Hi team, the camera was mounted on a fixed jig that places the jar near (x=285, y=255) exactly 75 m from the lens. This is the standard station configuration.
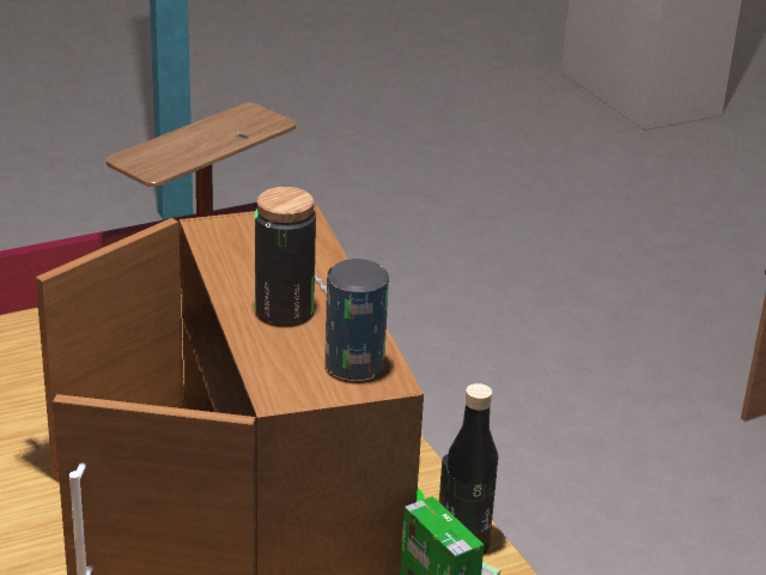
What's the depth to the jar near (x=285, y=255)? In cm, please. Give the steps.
75 m can't be right, so I'll go by the picture.
Actual span ~ 15.9 cm
Edges: (285, 187), (285, 325)
Apparent span = 325 - 187 = 138 px
Focal length ~ 1540 px
Depth = focal length * actual span / apparent span = 1540 * 15.9 / 138 = 177.4 cm
